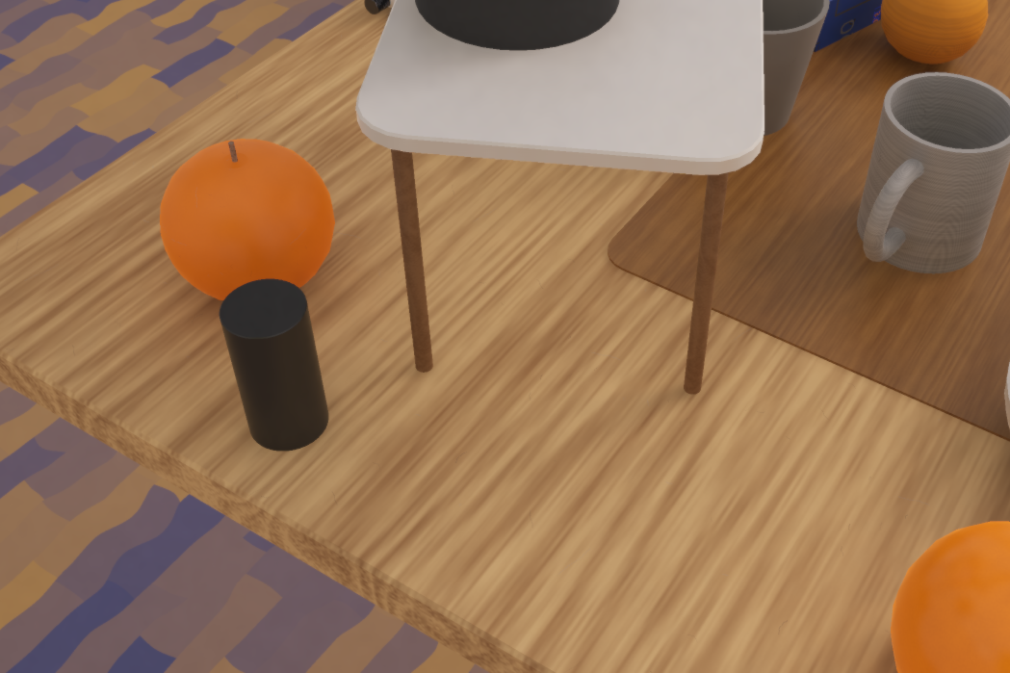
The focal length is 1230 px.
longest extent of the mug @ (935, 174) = 4.1 inches
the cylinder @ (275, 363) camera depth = 19.7 inches
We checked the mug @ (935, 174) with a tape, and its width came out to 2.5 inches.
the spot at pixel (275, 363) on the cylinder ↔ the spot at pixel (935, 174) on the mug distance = 12.4 inches
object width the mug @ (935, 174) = 2.5 inches
